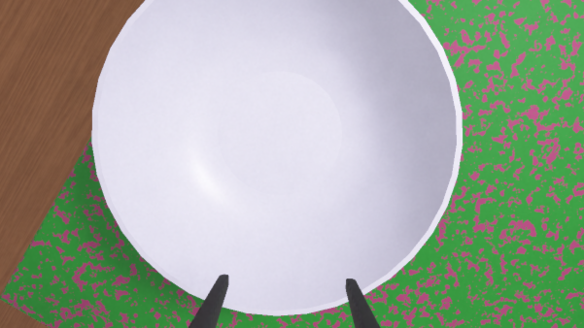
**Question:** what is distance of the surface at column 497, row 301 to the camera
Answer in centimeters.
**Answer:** 27.9 cm.

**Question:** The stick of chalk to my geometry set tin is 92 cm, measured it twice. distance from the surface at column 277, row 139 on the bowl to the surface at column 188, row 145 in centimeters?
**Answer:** 5.6 cm.

